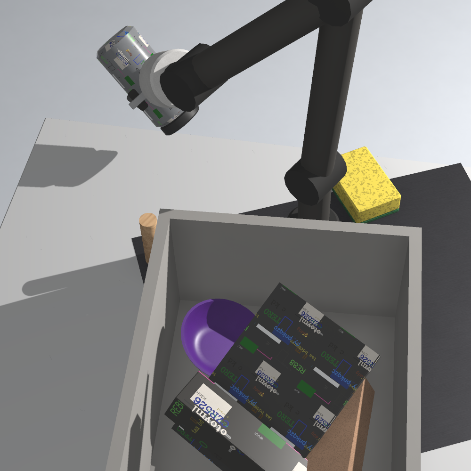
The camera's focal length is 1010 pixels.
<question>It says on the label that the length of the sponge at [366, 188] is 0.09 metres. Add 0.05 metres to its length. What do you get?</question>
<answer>0.14 metres</answer>
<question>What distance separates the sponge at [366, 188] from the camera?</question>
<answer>roughly 1.15 metres</answer>
